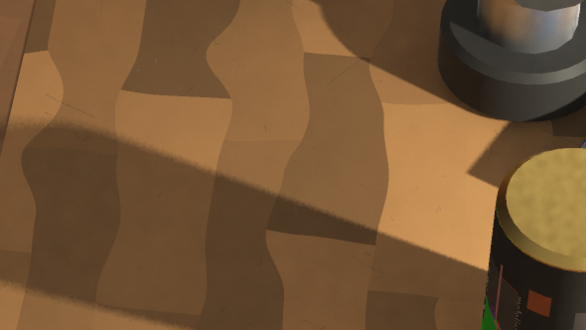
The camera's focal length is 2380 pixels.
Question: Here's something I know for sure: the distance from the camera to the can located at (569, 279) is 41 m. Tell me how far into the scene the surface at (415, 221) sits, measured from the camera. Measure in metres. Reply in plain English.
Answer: About 1.192 m.

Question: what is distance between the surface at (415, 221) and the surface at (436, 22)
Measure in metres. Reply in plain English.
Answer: 0.147 m

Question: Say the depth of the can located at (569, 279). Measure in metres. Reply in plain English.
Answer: That 41 m doesn't fit this picture. I'd estimate 1.035 m.

